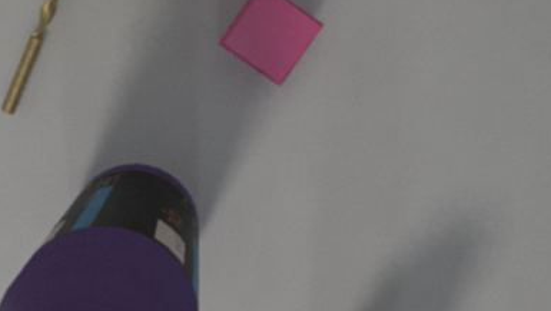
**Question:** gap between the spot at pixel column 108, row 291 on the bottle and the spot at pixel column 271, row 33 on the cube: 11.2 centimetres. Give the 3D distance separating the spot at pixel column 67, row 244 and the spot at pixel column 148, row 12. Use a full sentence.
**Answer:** The spot at pixel column 67, row 244 and the spot at pixel column 148, row 12 are 11.4 centimetres apart.

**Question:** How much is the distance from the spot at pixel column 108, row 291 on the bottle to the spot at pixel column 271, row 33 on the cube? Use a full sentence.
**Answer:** The direct distance between the spot at pixel column 108, row 291 on the bottle and the spot at pixel column 271, row 33 on the cube works out to 11.2 centimetres.

